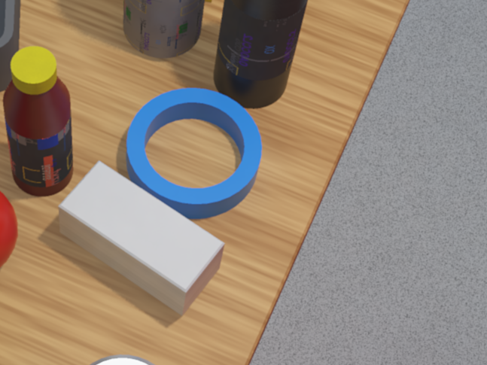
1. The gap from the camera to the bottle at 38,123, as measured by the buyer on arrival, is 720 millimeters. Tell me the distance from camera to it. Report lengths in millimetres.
720
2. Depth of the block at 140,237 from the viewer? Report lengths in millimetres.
744
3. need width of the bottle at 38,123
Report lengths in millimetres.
41
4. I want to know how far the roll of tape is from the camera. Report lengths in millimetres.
824
